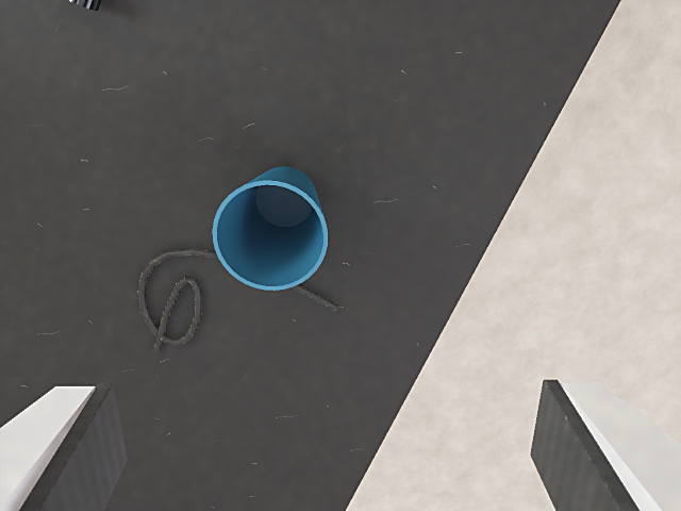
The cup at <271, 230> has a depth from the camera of 48.5 cm.
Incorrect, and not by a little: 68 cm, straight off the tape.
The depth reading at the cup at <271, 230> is 68 cm.
